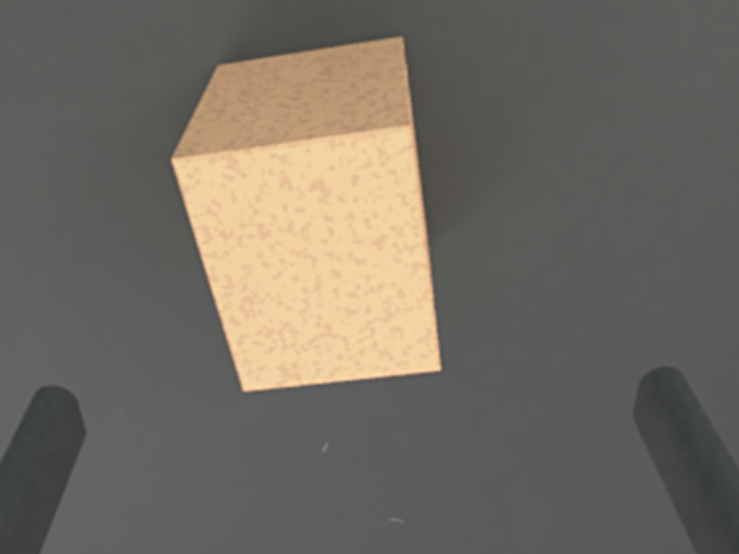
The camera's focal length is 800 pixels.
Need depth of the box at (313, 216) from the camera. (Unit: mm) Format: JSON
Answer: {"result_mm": 181}
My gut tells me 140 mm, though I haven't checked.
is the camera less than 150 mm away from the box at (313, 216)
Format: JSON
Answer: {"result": false}
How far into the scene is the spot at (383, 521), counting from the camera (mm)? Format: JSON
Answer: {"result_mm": 330}
